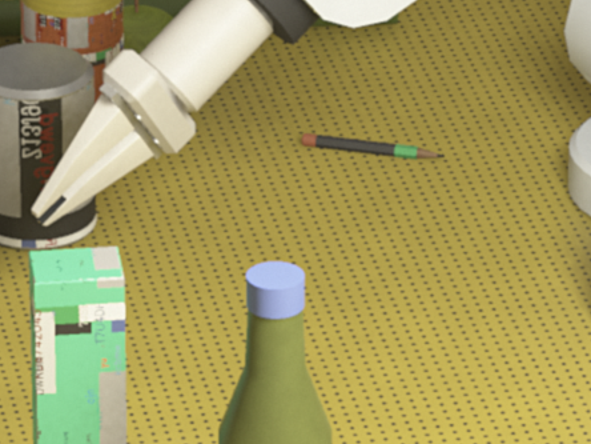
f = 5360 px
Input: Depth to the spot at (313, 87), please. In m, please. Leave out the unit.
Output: 3.48
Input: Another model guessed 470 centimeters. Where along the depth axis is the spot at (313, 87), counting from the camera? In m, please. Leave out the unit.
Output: 3.48
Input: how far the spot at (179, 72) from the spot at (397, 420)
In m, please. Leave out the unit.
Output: 0.24
